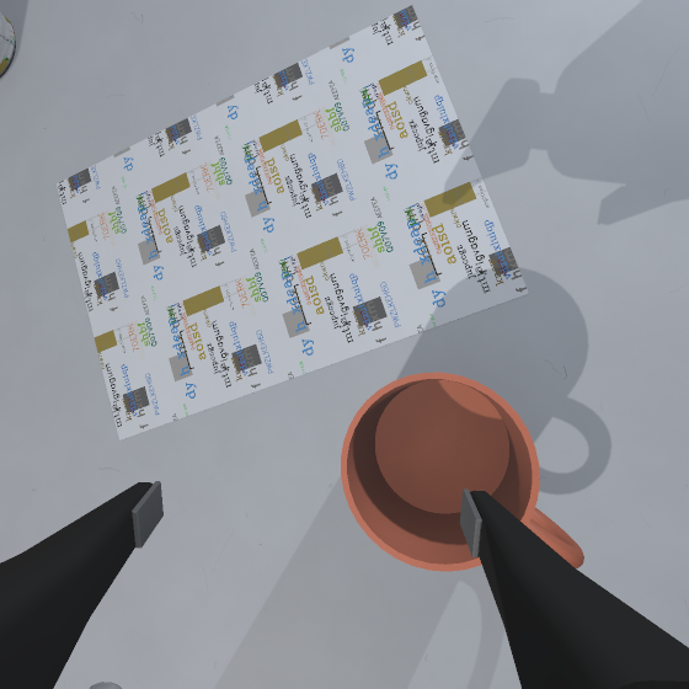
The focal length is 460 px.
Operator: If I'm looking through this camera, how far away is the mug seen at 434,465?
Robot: 27.7 centimeters
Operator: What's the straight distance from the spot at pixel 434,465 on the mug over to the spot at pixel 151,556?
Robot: 20.7 centimeters
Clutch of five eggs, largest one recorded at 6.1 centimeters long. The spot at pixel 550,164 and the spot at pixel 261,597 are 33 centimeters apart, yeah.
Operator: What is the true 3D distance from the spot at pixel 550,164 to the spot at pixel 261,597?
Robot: 33 centimeters
